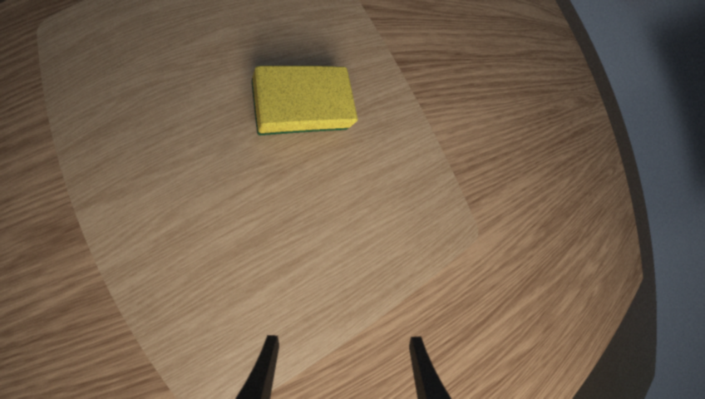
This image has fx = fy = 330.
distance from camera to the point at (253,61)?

27.8 cm

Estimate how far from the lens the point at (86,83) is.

20.9 cm

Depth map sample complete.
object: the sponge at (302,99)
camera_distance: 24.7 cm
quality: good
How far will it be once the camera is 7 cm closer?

17.7 cm

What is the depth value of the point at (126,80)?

21 cm

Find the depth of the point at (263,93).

23.5 cm

